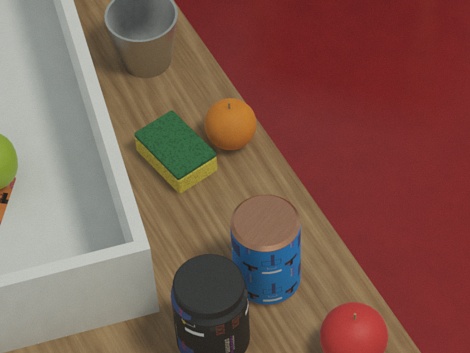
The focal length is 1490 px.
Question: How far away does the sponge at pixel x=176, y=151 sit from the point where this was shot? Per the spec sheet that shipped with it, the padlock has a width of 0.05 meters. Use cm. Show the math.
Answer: Physical span ≈ 6.3 cm
Edge pixels: (156, 170), (195, 132)
Span in pixels = √((195 − 156)² + (170 − 132)²) = 54 px
Depth = focal length × physical span / span in pixels = 1490 × 6.3 / 54 = 173.8 cm
